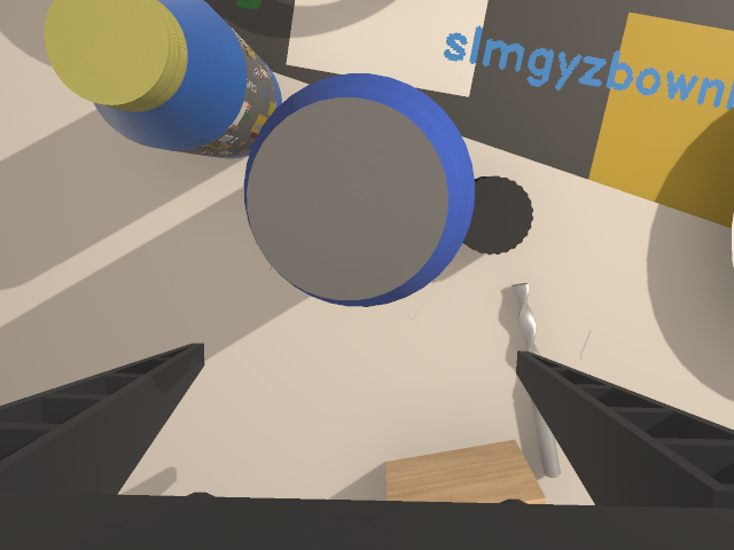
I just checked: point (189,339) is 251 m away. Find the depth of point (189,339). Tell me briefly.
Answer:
I think there's been a mix-up: it looks like 251 millimeters, not 251 m.
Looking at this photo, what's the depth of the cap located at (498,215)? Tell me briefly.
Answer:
218 millimeters or so.
